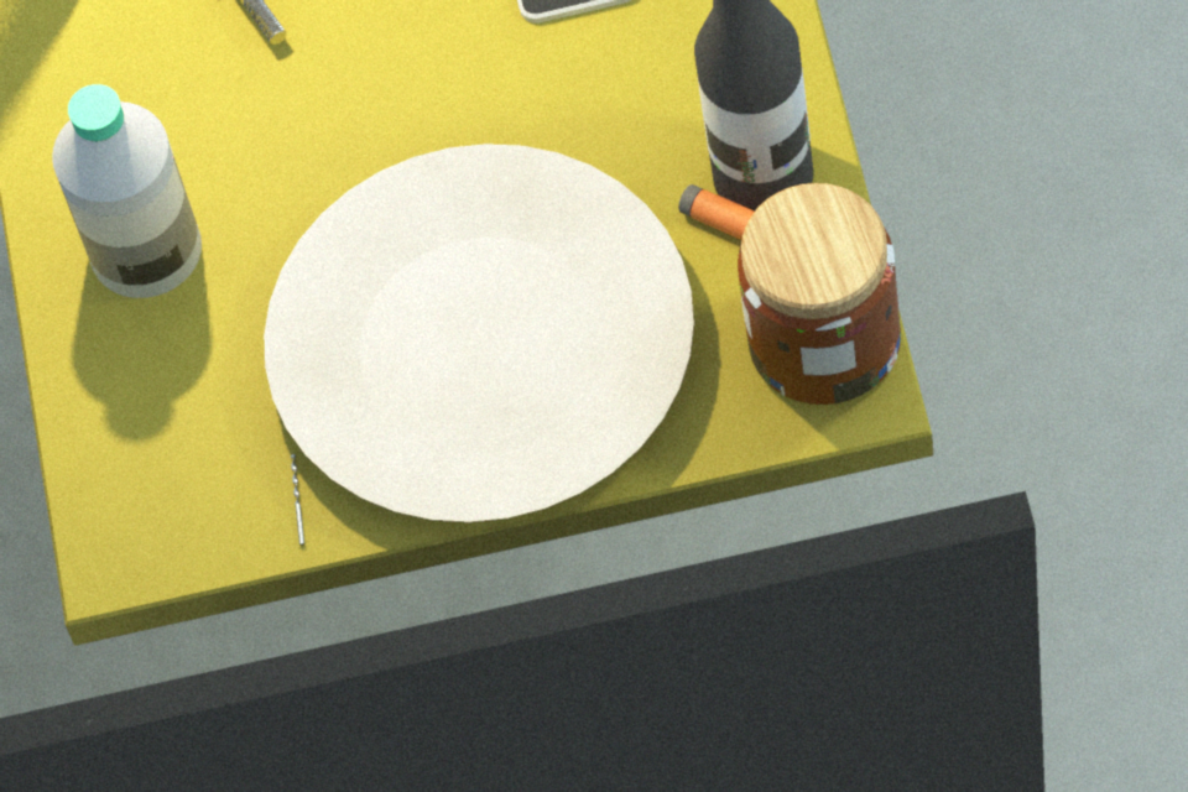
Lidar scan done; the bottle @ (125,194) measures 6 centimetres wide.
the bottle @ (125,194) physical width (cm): 6
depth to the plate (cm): 248
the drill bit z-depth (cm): 244
